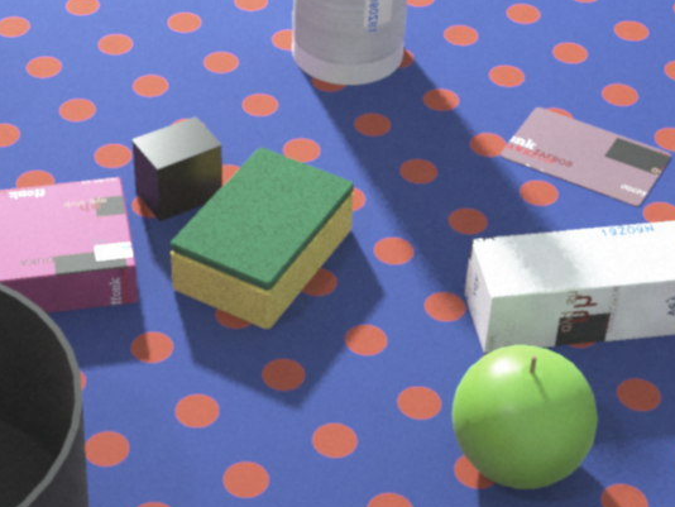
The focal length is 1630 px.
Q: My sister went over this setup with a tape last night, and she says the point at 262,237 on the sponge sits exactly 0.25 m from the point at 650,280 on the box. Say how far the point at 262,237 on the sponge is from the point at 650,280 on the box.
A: 0.25 m.
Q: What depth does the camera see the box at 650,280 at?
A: Approximately 1.04 m.
